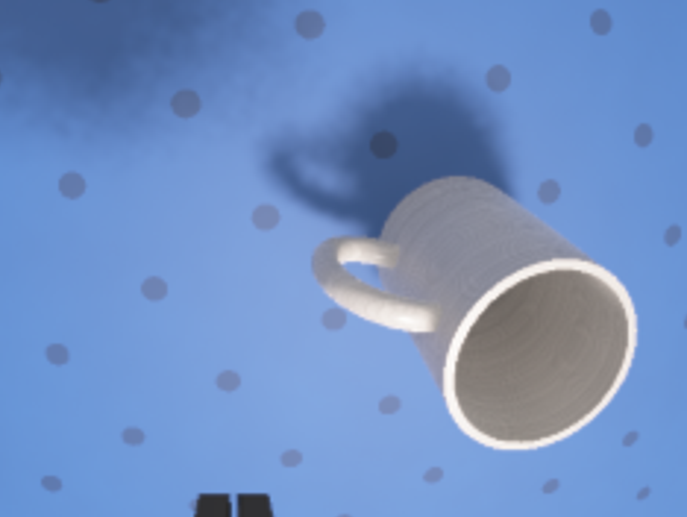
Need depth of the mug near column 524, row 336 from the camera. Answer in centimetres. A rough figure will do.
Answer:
26 cm
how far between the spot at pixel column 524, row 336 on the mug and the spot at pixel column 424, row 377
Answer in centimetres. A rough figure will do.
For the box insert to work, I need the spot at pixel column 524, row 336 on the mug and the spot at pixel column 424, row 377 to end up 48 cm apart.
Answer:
6 cm
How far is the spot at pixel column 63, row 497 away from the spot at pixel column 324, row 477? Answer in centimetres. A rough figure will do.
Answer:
14 cm
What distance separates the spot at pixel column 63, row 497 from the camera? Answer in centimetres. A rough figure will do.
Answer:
29 cm
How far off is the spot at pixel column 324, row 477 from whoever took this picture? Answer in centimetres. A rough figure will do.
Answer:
31 cm
